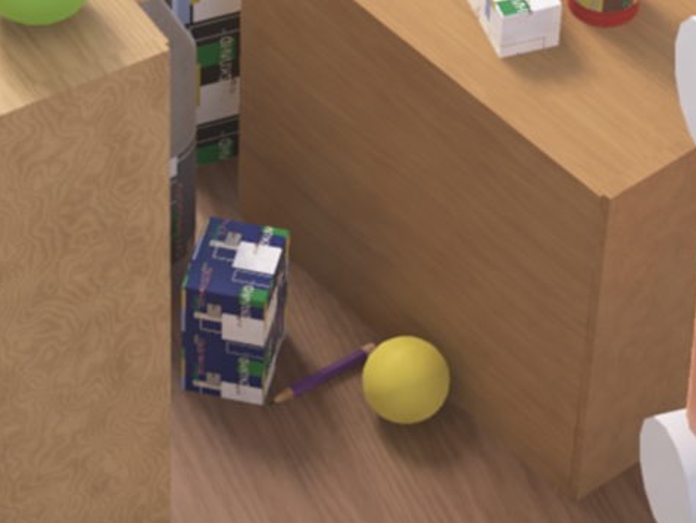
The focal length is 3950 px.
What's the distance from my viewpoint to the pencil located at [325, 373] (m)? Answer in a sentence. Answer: The camera is separated from the pencil located at [325, 373] by 3.06 m.
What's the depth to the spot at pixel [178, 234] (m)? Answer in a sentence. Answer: The depth at the spot at pixel [178, 234] is 3.08 m.
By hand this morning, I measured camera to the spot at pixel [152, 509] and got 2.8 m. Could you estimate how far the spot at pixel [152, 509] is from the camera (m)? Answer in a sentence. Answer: The distance between the lens and the spot at pixel [152, 509] is 2.8 m.
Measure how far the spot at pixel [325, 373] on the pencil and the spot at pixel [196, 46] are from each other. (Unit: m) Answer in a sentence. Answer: Between the spot at pixel [325, 373] on the pencil and the spot at pixel [196, 46], the distance is 0.3 m.
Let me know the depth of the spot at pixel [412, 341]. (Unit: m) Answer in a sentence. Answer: The depth at the spot at pixel [412, 341] is 3.16 m.
